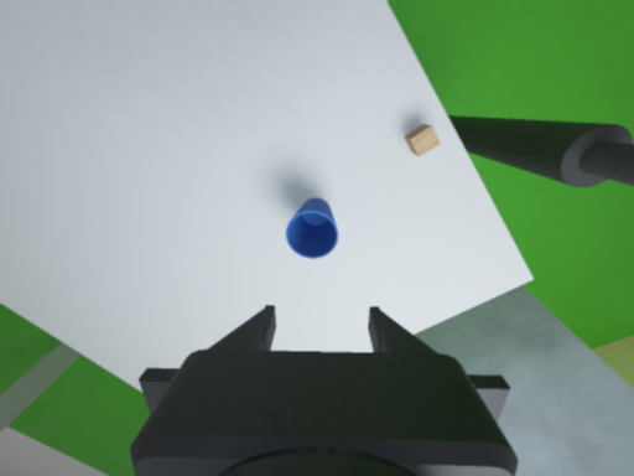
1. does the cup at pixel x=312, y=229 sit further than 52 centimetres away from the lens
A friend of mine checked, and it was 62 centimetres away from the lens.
yes
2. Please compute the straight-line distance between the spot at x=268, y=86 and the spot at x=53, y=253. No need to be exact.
77 centimetres
